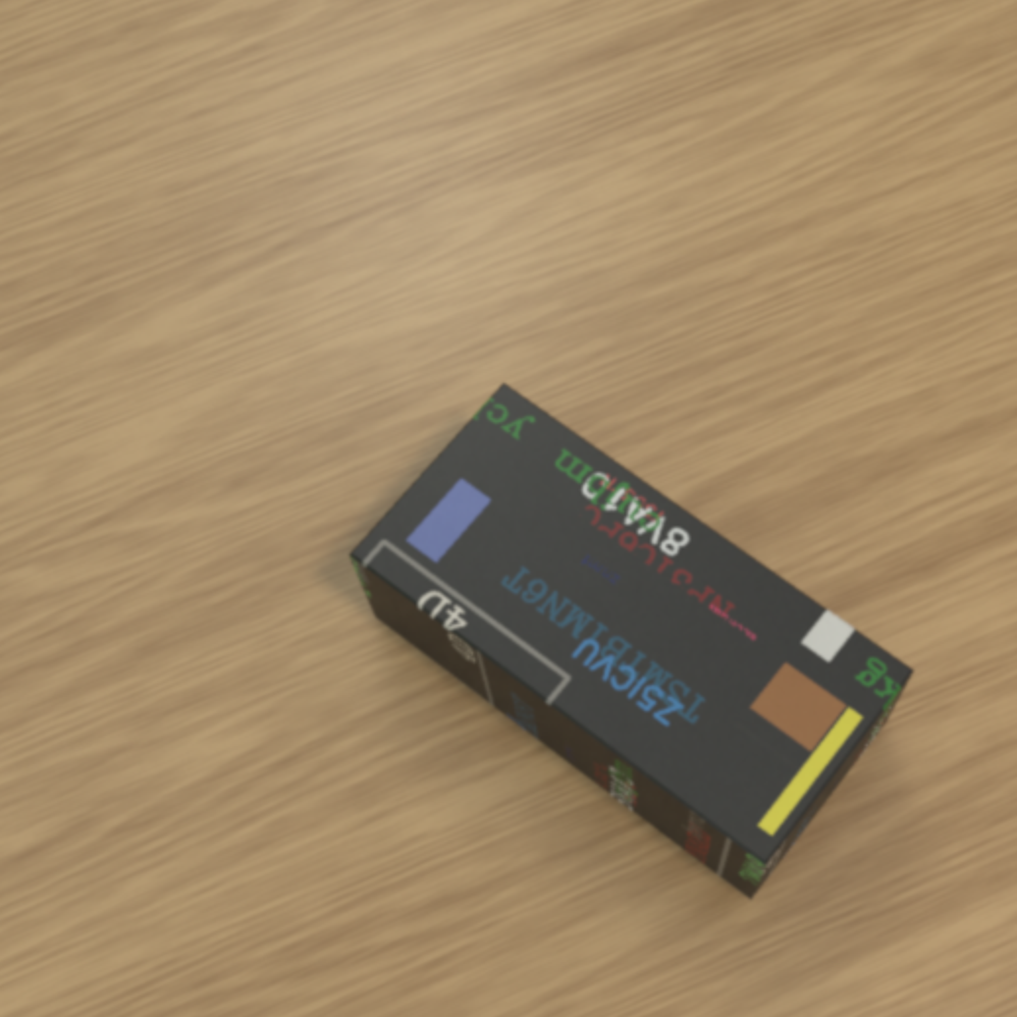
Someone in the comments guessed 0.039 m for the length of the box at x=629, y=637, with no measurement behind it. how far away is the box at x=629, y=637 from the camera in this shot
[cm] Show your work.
Real size: about 13.8 cm
Edges: (420, 475), (835, 787)
Apparent size = sqrt((835 - 420)^2 + (787 - 475)^2) = 519 px
Focal length: about 1530 px
Depth = focal length * real size / apparent size = 1530 * 13.8 / 519 = 40.7 cm
